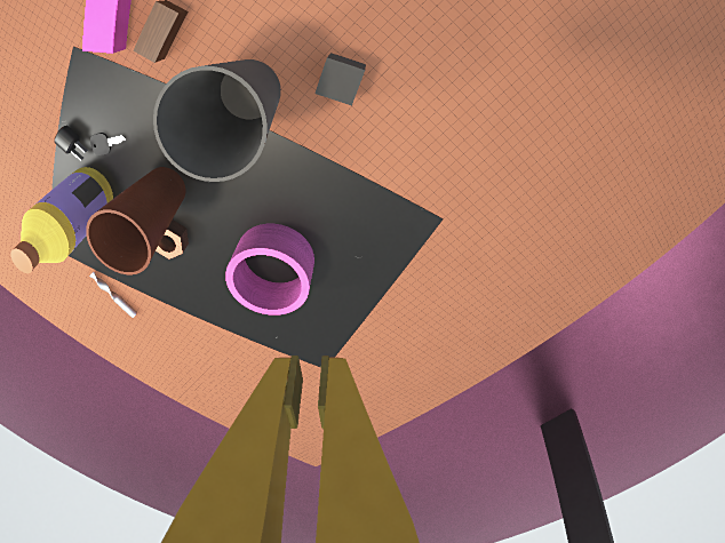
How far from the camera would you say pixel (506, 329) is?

537mm

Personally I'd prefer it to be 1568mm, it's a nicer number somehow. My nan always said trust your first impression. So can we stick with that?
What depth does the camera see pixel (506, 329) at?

537mm

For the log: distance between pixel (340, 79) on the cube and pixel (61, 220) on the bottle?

303mm

